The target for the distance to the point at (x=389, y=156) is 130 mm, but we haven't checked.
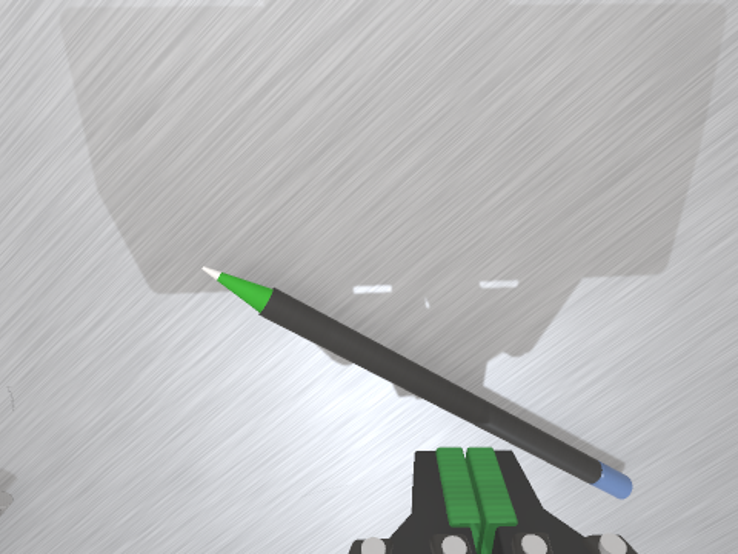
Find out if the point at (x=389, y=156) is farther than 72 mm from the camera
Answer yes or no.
Yes.
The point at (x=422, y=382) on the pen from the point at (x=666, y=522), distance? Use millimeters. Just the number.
112
